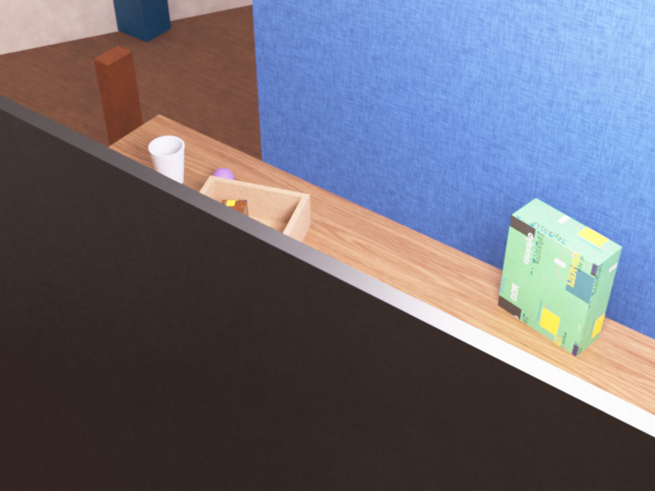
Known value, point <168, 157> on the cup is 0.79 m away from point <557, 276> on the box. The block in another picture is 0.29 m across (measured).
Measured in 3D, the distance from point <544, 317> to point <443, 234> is 0.72 m.
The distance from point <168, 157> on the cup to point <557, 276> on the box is 0.79 m.
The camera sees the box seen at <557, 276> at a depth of 1.57 m.
